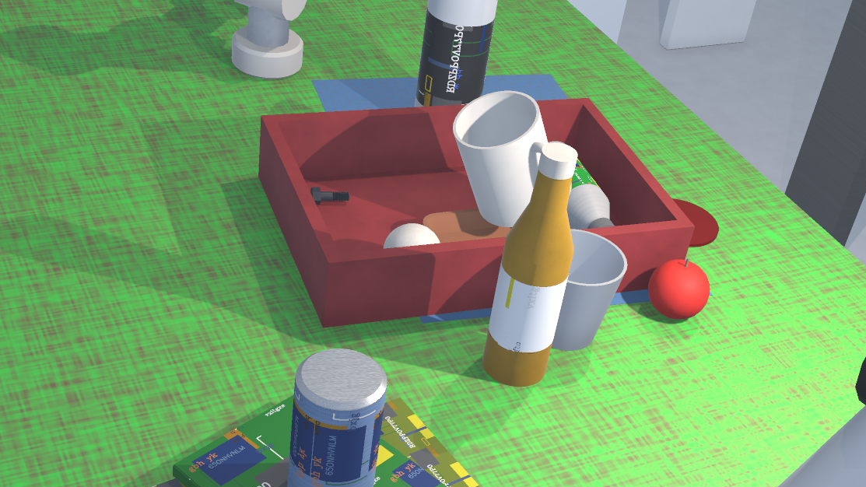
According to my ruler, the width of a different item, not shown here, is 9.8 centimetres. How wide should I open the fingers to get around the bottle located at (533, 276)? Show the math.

Depth ≈ 108.4 cm
Opposite edges: (502, 257), (569, 272)
Size in pixels = sqrt((569 - 502)^2 + (272 - 257)^2) = 69 px
Focal length ≈ 1260 px
Real size = depth * size in pixels / focal length = 108.4 * 69 / 1260 = 5.9 cm
